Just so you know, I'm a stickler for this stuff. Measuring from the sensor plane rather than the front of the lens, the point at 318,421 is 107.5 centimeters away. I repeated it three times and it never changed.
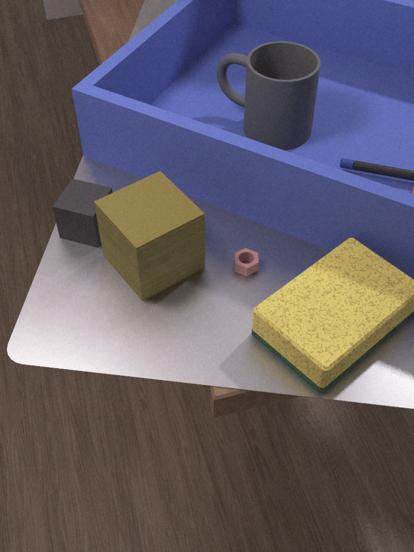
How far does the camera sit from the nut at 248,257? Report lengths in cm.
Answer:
Around 48 centimetres.
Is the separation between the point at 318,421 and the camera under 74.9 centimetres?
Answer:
No.
